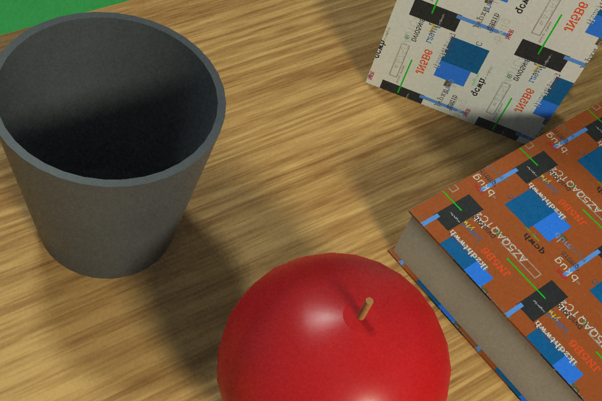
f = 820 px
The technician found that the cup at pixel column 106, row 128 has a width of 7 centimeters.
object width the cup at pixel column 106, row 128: 7 centimeters
